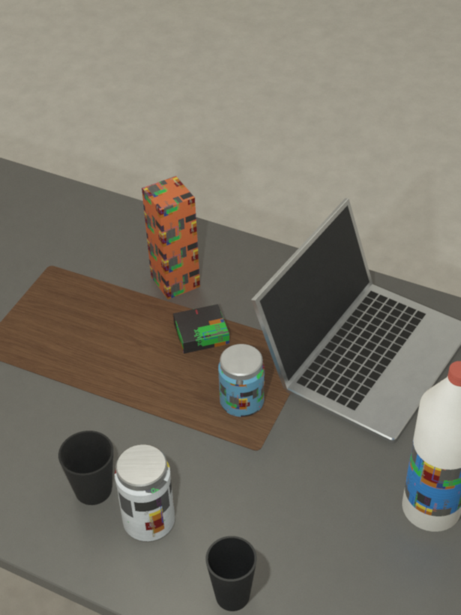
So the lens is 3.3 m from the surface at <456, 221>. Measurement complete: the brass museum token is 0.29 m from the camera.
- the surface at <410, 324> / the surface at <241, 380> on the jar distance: 0.39 m
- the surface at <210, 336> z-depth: 1.82 m
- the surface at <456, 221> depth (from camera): 3.3 m
